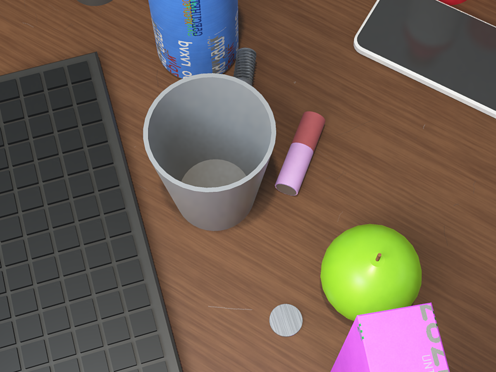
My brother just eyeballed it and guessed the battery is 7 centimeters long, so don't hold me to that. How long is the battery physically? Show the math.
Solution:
Depth ≈ 64.5 cm
Edge pixels: (284, 193), (316, 112)
Size in the image = sqrt((316 - 284)^2 + (193 - 112)^2) = 87 px
Focal length ≈ 850 px
True size = depth * size in the image / focal length = 64.5 * 87 / 850 = 6.6 cm
